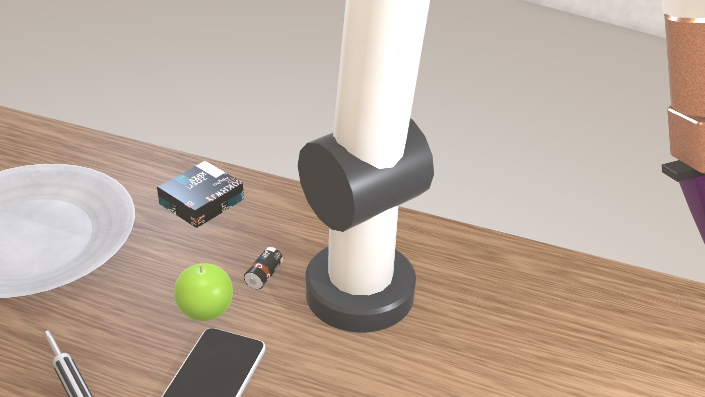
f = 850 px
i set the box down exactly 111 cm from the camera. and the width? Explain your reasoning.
Distance: about 111.0 cm (given)
Endpoints: (170, 211), (230, 175)
Apparent span = sqrt((230 - 170)^2 + (211 - 175)^2) = 70 px
Physical span = distance * apparent span / focal length = 111.0 * 70 / 850 = 9.1 cm
